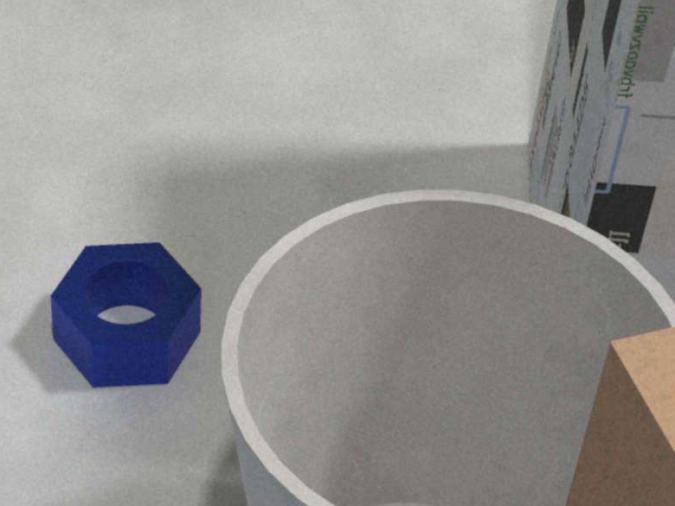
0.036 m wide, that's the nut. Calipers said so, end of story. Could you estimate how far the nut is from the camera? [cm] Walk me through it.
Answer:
Actual size = 3.6 cm (your figure)
Edges: (52, 318), (200, 311)
Size in pixels = √((200 − 52)² + (318 − 311)²) = 148 px
Focal length ≈ 1920 px
Distance = focal length × actual size ÷ size in pixels = 1920 × 3.6 ÷ 148 = 46.7 cm
